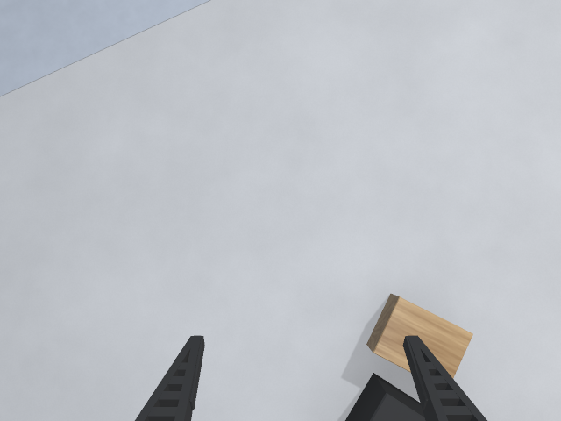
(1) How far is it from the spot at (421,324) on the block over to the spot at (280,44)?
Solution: 19.9 cm
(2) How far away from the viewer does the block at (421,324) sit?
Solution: 23.5 cm
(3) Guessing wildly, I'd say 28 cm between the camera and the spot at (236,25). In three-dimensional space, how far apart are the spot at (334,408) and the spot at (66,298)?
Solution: 18.3 cm
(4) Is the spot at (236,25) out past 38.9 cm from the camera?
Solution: no
